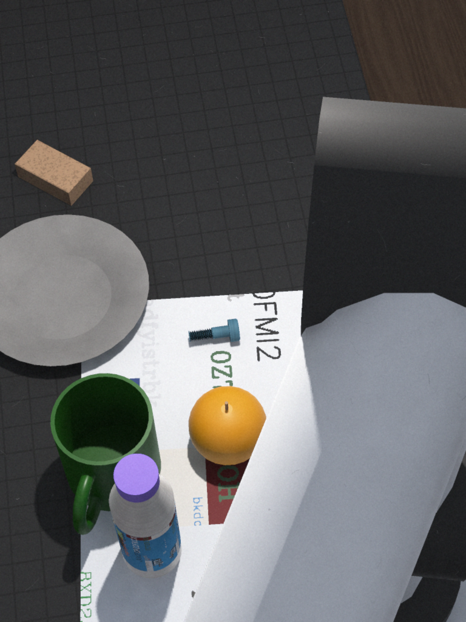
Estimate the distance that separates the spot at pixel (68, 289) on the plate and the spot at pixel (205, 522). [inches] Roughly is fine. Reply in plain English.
Looks like 10 inches.
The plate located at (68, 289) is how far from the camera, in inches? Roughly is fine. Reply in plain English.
About 42 inches from the camera.
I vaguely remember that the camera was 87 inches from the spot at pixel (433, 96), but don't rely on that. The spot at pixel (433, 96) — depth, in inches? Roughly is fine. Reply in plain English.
Maybe 86 inches.
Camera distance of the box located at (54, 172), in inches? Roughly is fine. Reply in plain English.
The camera is 44 inches from the box located at (54, 172).
